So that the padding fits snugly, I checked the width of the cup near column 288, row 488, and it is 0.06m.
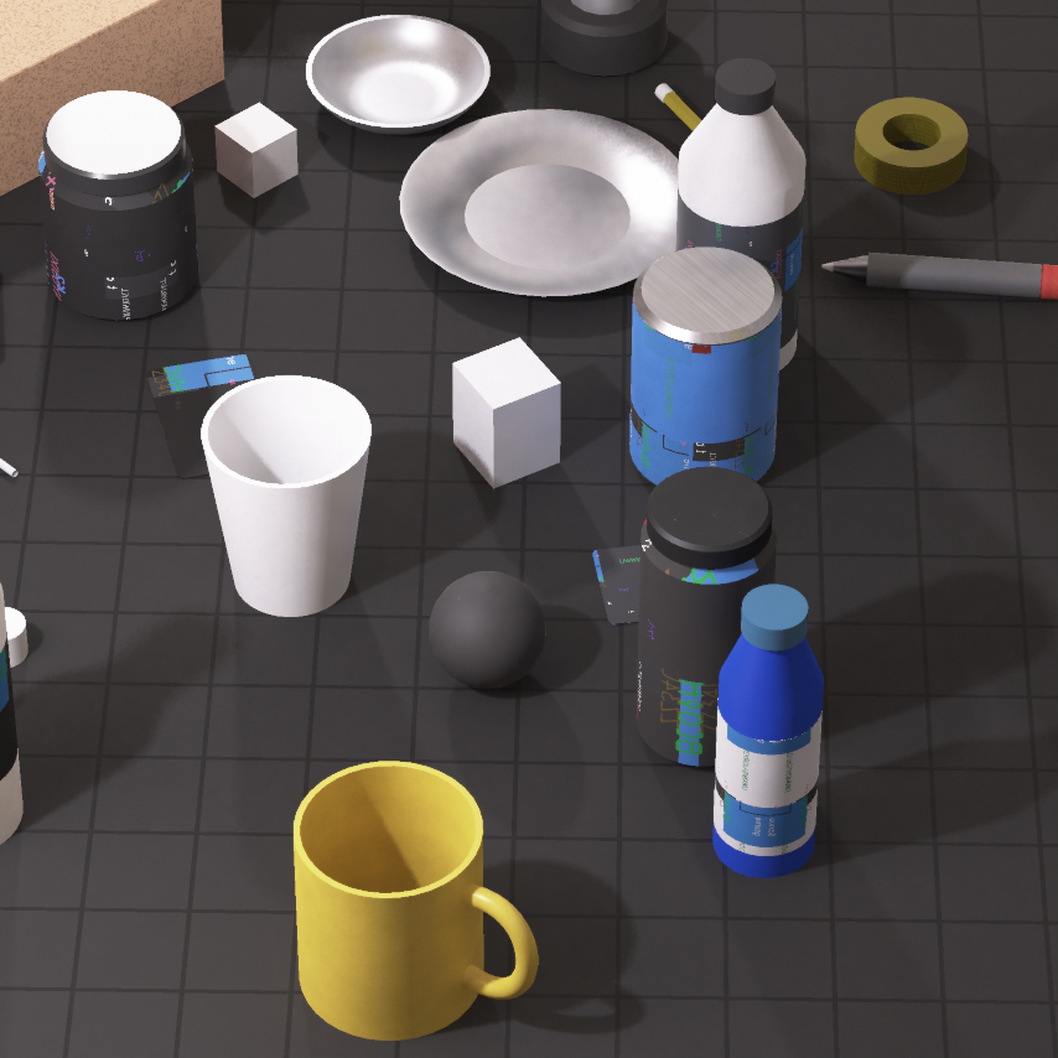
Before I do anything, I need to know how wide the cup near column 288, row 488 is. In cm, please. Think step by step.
Physical size ≈ 6.0 cm (your figure)
So the width is 6.0 cm.
